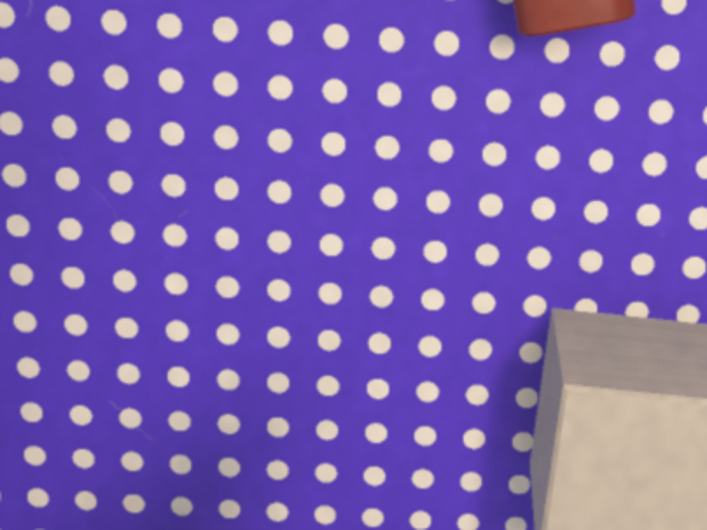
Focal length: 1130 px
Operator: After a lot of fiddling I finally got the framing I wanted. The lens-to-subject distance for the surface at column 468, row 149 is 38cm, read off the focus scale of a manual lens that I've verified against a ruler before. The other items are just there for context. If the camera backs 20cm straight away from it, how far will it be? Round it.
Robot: 58cm
